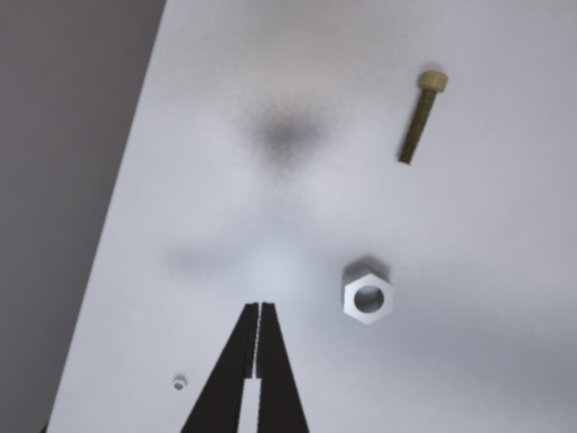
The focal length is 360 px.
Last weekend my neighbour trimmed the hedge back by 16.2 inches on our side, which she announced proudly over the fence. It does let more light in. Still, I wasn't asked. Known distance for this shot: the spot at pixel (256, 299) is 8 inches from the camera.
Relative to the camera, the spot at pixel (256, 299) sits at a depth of 8 inches.
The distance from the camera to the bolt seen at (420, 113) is 6.8 inches.
